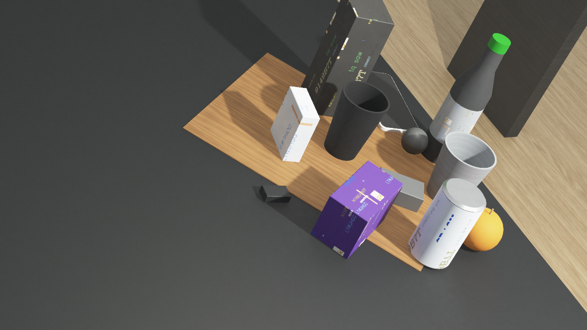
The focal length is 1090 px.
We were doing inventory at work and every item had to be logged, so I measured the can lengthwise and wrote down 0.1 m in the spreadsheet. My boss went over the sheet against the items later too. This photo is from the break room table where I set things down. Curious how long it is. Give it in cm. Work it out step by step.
True size = 10.0 cm (as stated)
No estimate is needed, so the answer is 10.0 cm.
